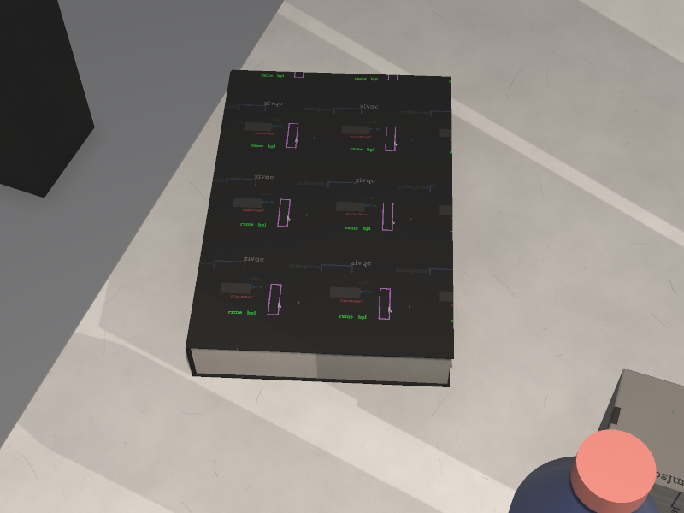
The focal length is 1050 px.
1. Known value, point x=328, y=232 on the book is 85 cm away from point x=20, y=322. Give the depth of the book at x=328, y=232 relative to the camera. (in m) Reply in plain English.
0.558 m from the camera.
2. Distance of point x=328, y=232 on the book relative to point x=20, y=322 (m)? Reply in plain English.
It comes to 0.85 m.
